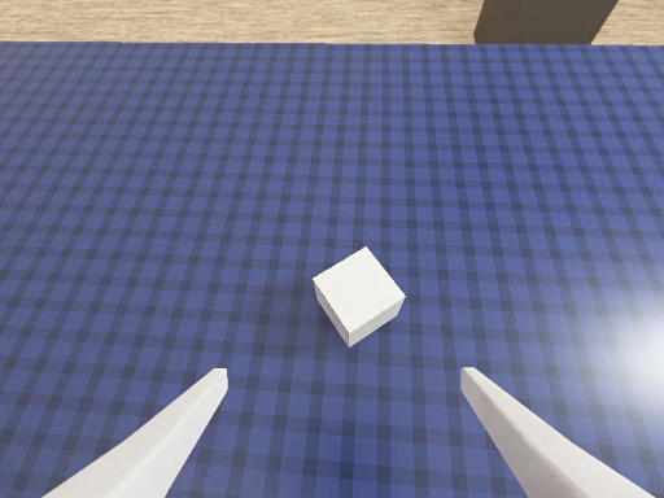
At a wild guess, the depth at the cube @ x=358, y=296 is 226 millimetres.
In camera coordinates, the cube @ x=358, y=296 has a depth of 232 millimetres.
